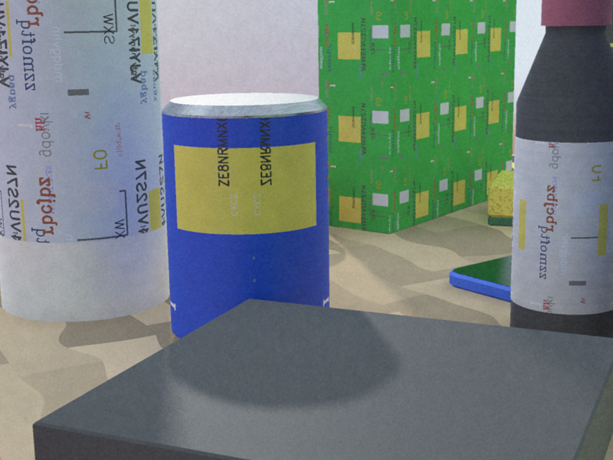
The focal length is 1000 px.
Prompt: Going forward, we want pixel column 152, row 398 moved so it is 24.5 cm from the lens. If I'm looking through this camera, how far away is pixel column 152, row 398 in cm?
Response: 31.5

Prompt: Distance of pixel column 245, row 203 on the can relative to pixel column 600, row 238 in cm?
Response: 15.5

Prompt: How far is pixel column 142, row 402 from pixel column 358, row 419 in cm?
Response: 6.8

